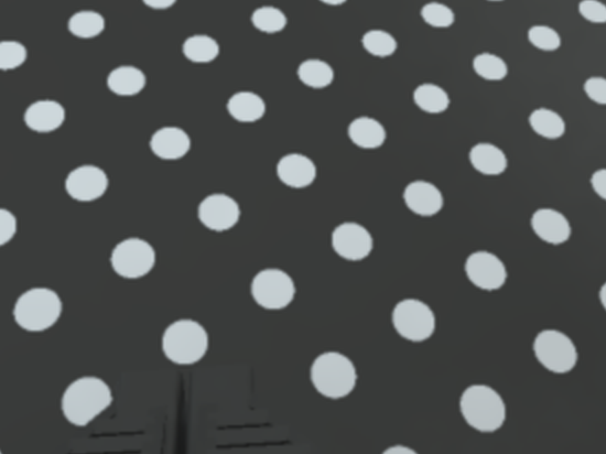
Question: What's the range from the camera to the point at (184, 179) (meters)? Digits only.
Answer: 0.21

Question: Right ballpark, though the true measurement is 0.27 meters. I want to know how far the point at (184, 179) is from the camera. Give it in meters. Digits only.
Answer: 0.27

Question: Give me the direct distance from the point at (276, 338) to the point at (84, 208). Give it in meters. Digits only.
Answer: 0.08

